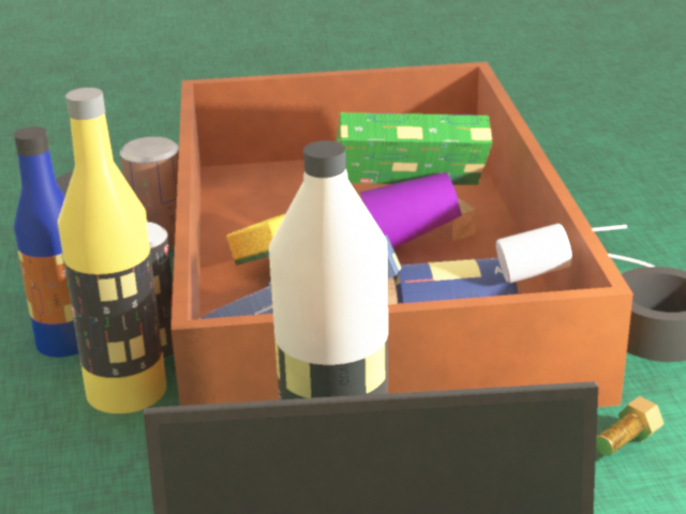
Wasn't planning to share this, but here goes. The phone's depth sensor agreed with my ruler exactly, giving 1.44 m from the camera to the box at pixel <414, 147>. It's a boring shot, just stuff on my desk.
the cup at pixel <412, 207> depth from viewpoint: 1.45 m
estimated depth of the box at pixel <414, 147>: 1.44 m
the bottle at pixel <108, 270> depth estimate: 1.14 m
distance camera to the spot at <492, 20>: 2.33 m
